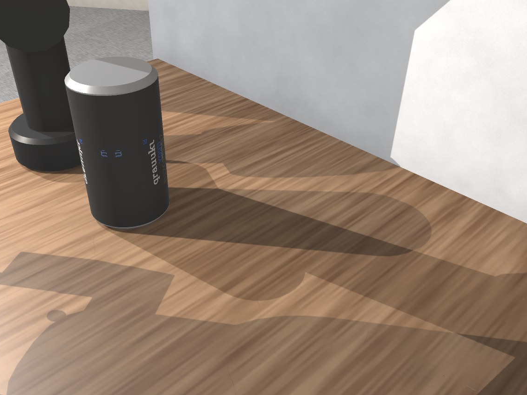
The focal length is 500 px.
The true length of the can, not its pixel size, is 5.2 inches.
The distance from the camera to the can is 13.9 inches.
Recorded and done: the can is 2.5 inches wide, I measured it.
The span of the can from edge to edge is 2.5 inches.
